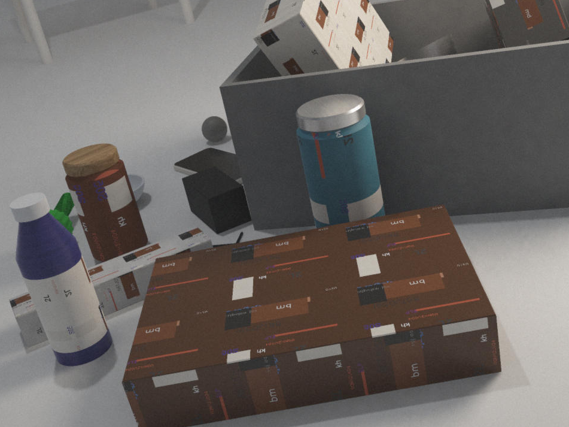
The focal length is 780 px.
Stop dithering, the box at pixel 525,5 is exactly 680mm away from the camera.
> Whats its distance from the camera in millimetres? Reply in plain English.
The distance from the camera to the box at pixel 525,5 is 680mm.
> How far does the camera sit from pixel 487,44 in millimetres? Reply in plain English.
The camera is separated from pixel 487,44 by 848mm.
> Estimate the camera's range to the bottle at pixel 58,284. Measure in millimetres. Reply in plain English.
The z-distance from the camera to the bottle at pixel 58,284 is 563mm.
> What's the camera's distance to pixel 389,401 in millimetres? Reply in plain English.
Pixel 389,401 sits 484mm from the camera.
